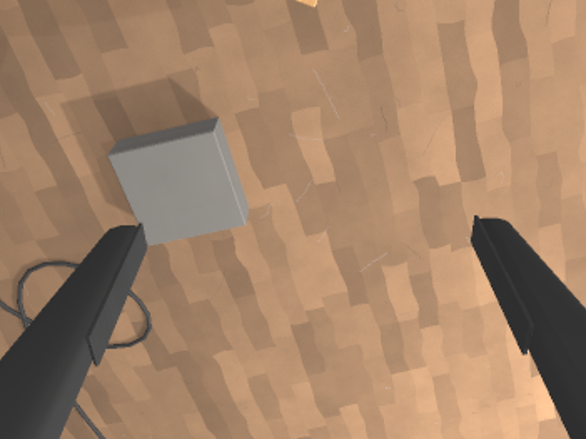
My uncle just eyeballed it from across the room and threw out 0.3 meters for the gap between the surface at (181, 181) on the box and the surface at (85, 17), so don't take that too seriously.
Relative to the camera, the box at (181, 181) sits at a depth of 0.359 meters.
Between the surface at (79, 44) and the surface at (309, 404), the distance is 0.346 meters.
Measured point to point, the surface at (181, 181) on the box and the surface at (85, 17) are 0.113 meters apart.
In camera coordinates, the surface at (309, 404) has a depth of 0.5 meters.
